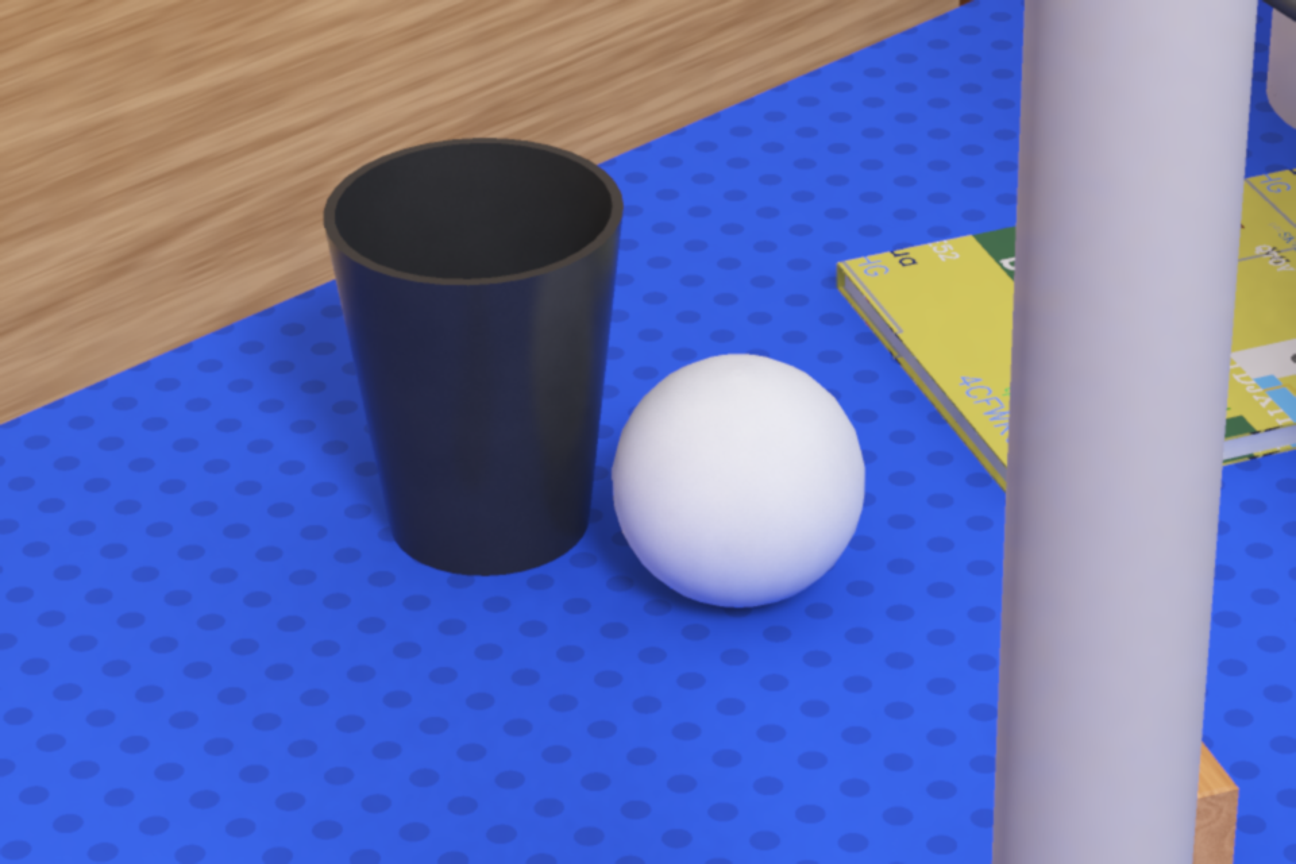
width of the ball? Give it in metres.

0.065 meters.

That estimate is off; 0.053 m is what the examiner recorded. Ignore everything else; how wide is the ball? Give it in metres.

0.053 meters.

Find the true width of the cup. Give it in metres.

0.055 meters.

